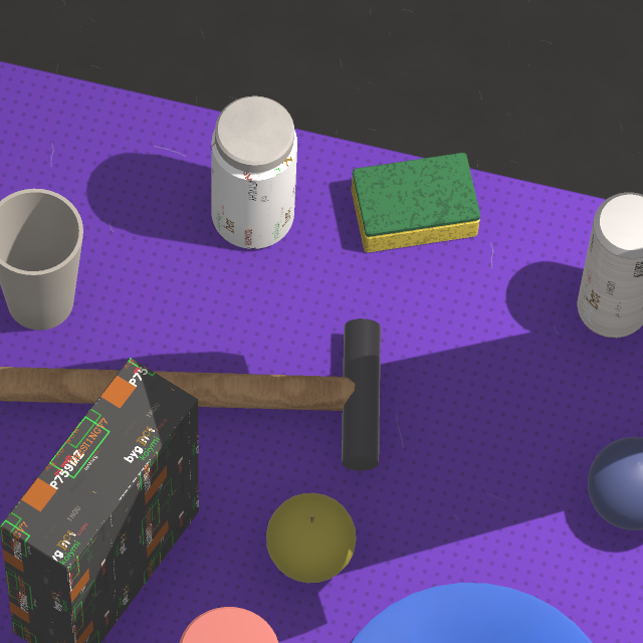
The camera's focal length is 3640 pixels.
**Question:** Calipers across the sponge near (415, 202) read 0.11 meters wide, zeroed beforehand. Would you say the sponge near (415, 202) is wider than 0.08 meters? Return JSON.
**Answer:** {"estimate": true}

